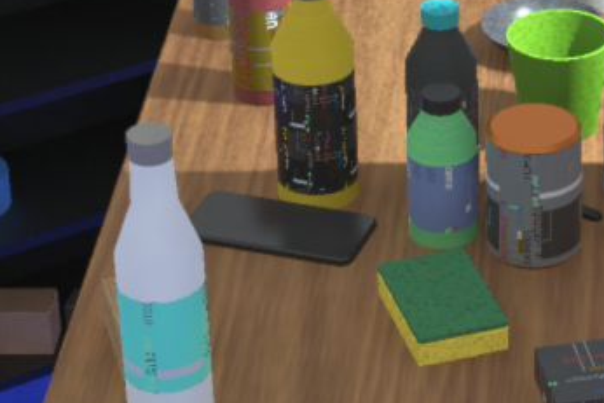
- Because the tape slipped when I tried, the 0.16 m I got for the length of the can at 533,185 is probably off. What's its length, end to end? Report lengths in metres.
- 0.13 m
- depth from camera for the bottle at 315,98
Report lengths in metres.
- 2.17 m
